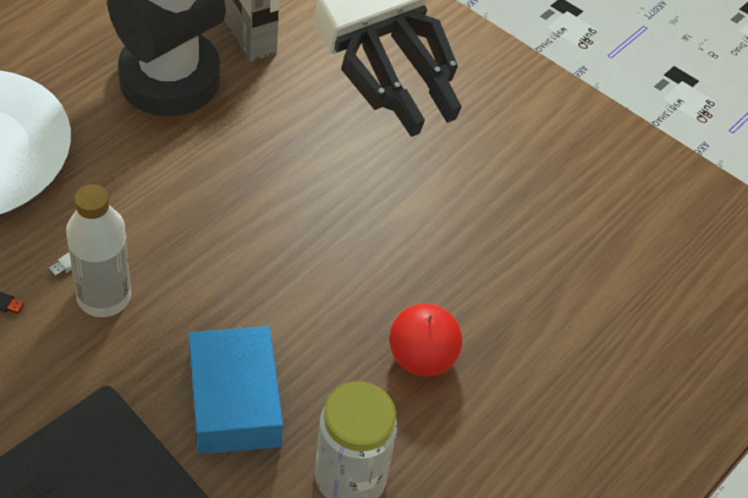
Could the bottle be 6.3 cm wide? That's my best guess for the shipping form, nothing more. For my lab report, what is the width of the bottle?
5.3 cm.

